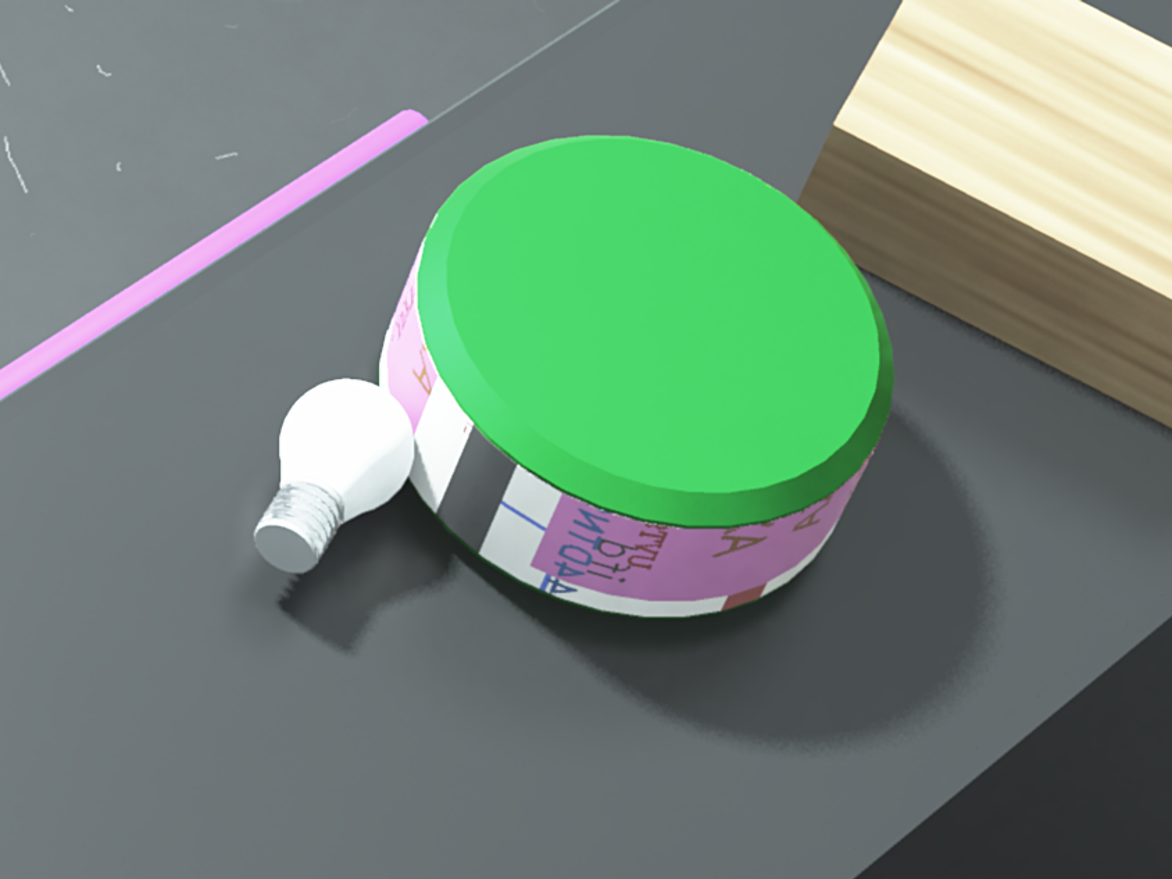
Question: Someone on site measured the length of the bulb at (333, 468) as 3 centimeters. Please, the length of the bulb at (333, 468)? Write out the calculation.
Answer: True size = 3.0 cm (your figure)
No estimate is needed, so the answer is 3.0 cm.
